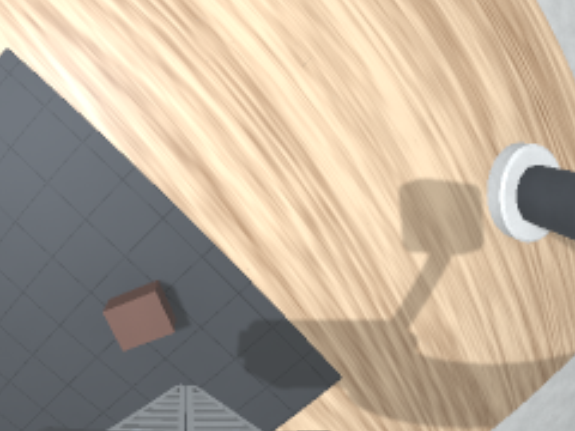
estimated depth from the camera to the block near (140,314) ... 280 mm.
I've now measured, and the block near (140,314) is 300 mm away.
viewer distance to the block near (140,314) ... 300 mm.
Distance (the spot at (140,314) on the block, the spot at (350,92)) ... 248 mm.
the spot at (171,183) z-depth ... 319 mm.
